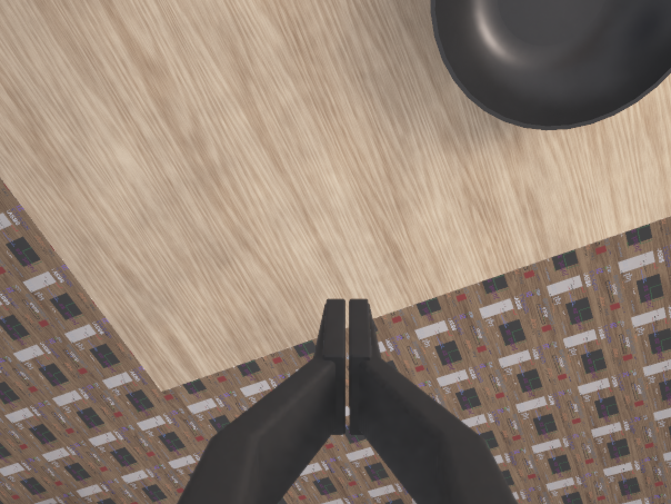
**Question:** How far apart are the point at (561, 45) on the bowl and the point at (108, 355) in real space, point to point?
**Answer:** Around 1559 millimetres, point to point.

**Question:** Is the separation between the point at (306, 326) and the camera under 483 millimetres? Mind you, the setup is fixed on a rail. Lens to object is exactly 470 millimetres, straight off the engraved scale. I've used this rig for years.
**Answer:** yep

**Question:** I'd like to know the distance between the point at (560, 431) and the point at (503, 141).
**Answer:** 1425 millimetres

